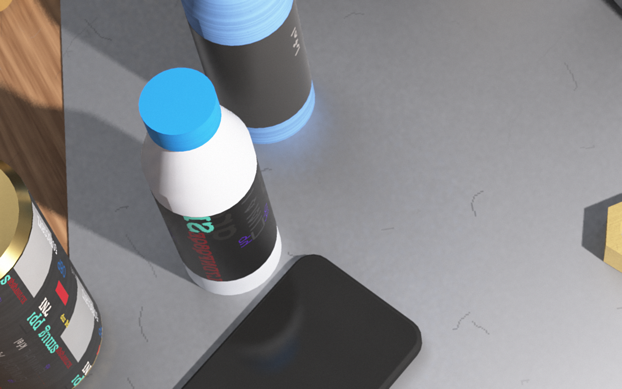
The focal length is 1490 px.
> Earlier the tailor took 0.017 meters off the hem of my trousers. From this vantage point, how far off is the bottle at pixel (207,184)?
0.589 meters
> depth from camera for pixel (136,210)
0.7 meters
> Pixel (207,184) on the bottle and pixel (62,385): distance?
0.125 meters
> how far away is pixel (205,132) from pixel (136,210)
0.141 meters
